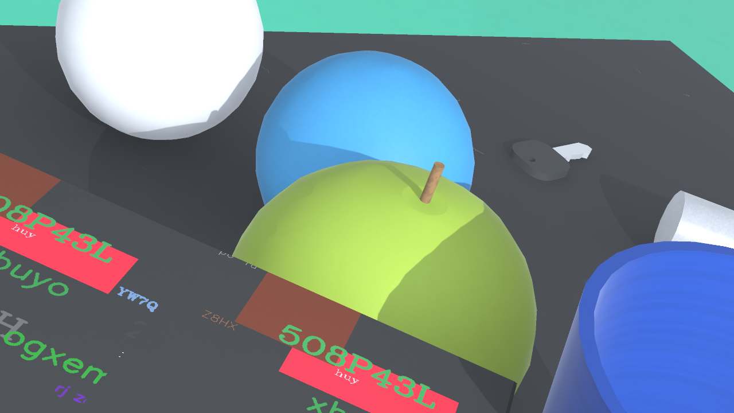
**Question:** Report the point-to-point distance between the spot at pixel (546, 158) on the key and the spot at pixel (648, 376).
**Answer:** roughly 19.9 cm

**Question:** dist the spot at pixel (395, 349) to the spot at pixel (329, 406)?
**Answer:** roughly 2.2 cm

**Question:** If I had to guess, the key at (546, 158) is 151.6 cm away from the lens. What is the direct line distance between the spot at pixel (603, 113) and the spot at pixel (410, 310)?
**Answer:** roughly 28.4 cm

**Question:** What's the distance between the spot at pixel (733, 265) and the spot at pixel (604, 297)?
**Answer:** roughly 3.7 cm

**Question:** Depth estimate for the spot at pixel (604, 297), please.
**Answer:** roughly 21.4 cm

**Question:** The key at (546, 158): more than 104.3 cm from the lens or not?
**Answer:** no

